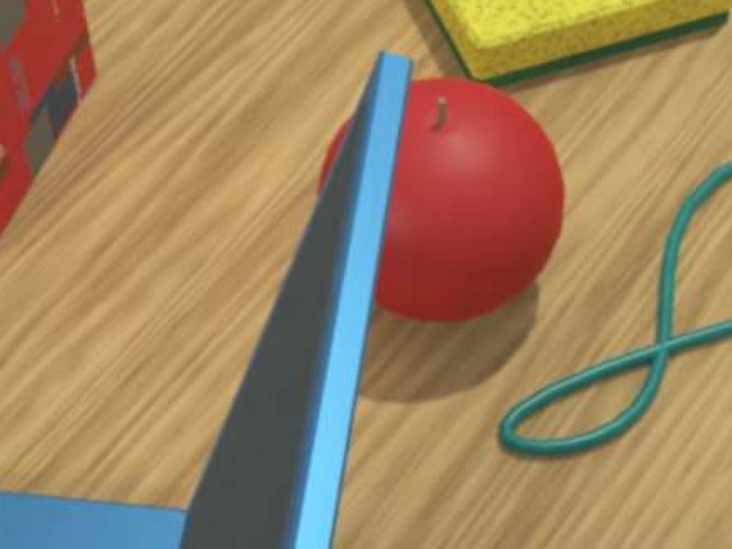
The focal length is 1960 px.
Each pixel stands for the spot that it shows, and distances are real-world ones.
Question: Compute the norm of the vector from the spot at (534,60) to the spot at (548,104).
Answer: 1.7 centimeters

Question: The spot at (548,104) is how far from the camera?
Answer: 73.1 centimeters

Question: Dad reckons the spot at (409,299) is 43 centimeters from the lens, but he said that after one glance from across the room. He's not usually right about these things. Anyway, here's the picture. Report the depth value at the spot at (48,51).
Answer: 69.7 centimeters

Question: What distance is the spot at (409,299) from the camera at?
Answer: 63.2 centimeters

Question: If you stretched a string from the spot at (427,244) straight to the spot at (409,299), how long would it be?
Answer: 2.4 centimeters

